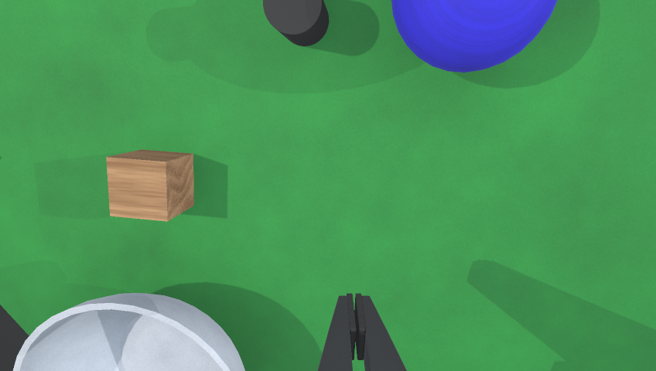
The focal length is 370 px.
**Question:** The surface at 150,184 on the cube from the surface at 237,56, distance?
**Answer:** The distance is about 0.071 m.

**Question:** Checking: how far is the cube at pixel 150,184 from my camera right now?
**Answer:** It's roughly 0.165 m from the lens.

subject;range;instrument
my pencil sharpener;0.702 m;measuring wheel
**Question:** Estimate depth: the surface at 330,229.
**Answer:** 0.19 m, roughly.

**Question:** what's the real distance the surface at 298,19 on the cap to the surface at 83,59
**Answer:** Somewhere around 0.116 m.

